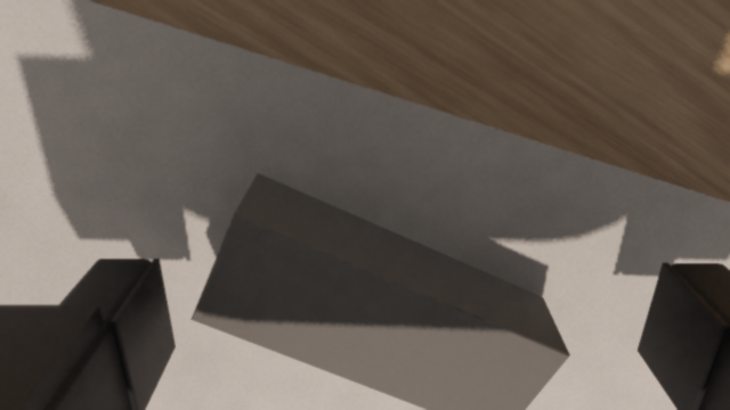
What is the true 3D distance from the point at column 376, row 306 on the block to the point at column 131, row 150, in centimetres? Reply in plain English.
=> My estimate is 6.8 cm.
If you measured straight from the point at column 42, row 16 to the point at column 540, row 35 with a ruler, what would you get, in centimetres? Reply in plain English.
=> The distance is about 10.6 cm.
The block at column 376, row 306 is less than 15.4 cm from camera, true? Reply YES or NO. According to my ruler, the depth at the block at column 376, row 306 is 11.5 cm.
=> YES
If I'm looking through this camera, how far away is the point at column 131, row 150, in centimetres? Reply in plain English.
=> That's 12.6 cm.
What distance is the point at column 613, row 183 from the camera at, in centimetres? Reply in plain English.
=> 12.6 cm from the camera.
